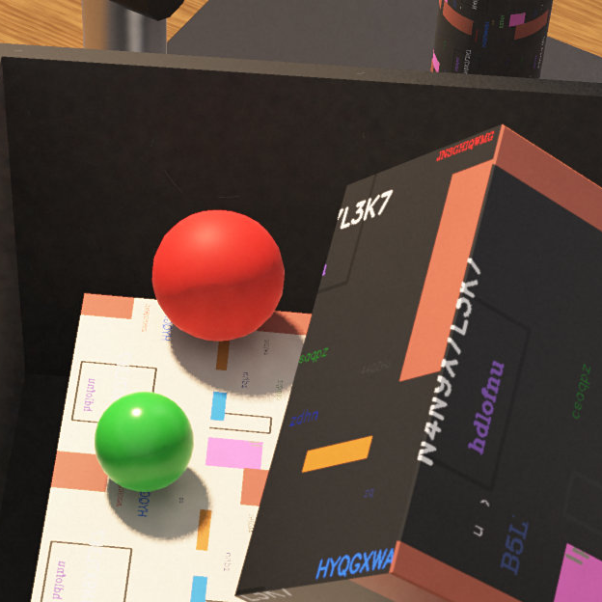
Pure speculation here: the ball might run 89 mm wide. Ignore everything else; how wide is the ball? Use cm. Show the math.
Distance ≈ 91.8 cm
Endpoints: (95, 441), (193, 441)
Span in pixels = 193 - 95 = 98 px
Focal length ≈ 2170 px
True span = distance * span in pixels / focal length = 91.8 * 98 / 2170 = 4.1 cm
